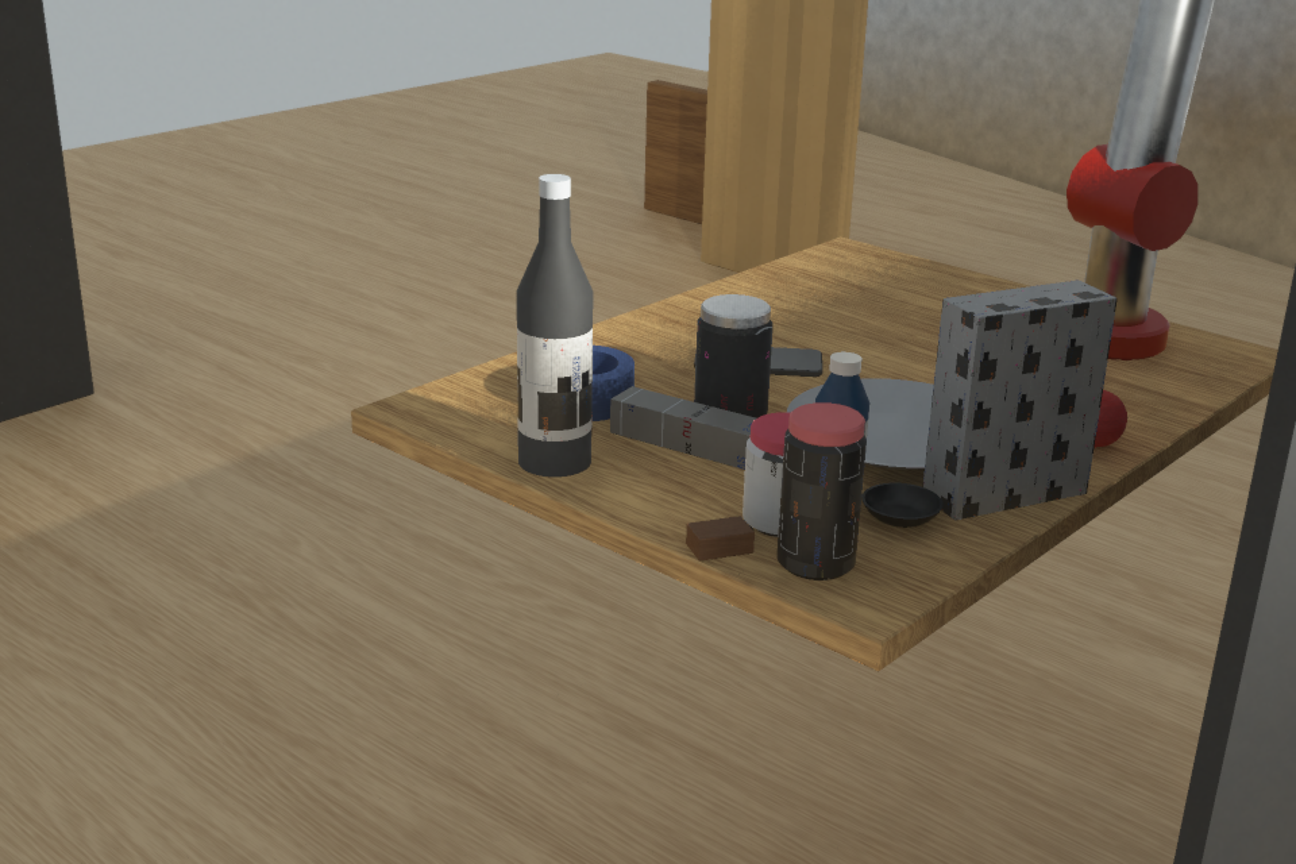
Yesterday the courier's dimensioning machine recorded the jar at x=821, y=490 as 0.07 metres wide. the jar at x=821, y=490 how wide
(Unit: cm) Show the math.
Actual size = 7.0 cm (your figure)
Answer: 7.0 cm
